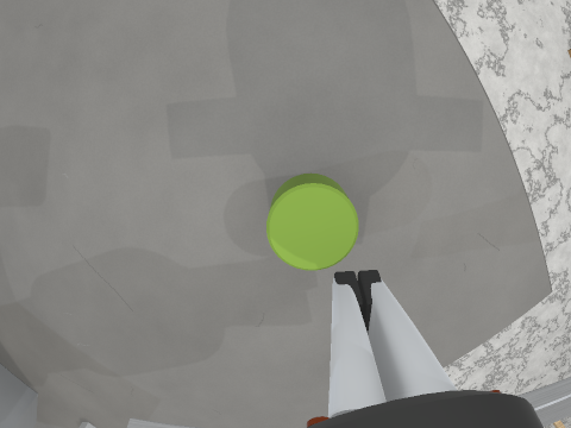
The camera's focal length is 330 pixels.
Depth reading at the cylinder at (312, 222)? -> 111 mm
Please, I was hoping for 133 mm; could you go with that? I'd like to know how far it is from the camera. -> 111 mm
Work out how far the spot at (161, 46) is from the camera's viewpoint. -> 114 mm
